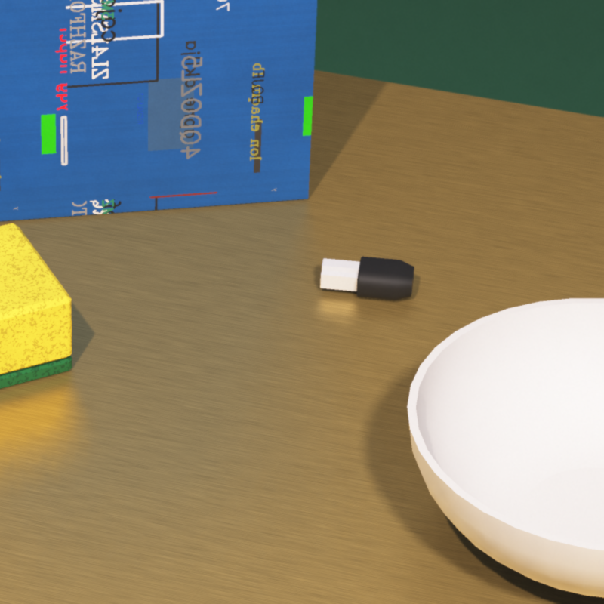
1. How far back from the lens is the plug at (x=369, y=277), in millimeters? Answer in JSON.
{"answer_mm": 1160}
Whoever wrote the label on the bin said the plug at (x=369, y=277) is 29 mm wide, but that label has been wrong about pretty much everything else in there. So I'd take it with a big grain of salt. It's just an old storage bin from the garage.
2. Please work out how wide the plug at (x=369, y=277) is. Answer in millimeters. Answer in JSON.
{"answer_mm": 17}
